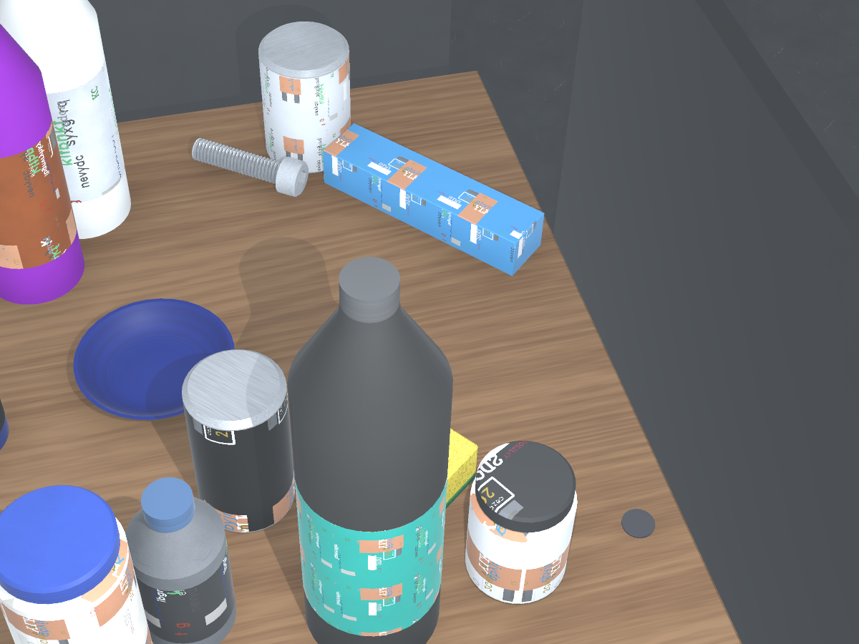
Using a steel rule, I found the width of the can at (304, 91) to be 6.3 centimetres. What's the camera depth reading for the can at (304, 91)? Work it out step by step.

Actual size = 6.3 cm (as stated)
Endpoints: (262, 98), (349, 96)
Size in pixels = √((349 - 262)² + (98 - 96)²) = 87 px
Focal length ≈ 1380 px
Distance from the camera = focal length × actual size / size in pixels = 1380 × 6.3 / 87 = 99.9 cm
